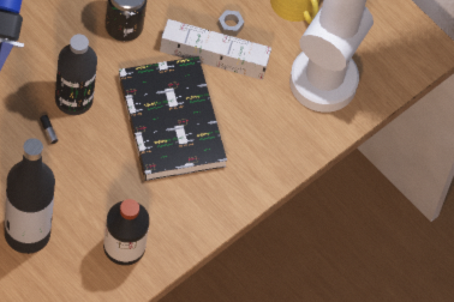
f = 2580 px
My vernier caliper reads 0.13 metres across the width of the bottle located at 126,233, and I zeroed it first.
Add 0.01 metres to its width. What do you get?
0.14 metres.
